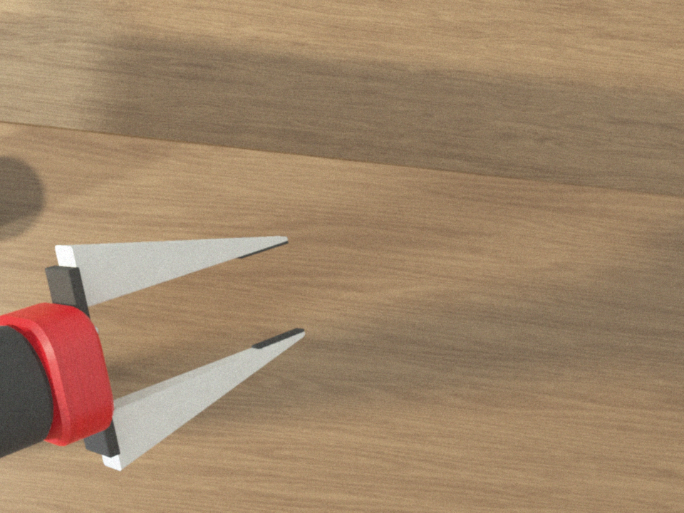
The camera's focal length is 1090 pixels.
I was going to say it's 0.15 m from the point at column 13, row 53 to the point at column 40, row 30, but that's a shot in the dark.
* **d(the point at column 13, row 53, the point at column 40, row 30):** 0.053 m
